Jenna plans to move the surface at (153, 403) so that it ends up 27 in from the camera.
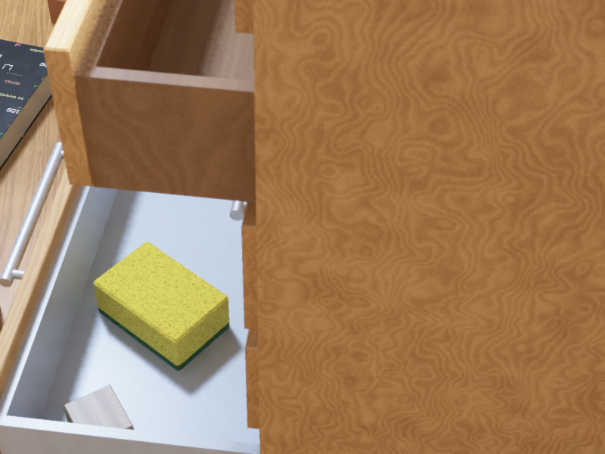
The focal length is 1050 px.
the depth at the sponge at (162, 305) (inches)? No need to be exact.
33
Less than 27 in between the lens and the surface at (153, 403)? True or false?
False
